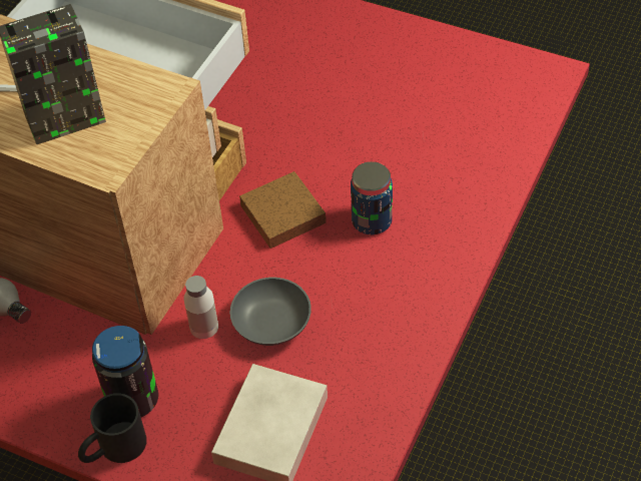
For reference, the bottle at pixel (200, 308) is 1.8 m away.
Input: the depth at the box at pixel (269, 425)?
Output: roughly 1.73 m
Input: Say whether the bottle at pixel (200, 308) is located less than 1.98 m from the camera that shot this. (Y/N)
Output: Y
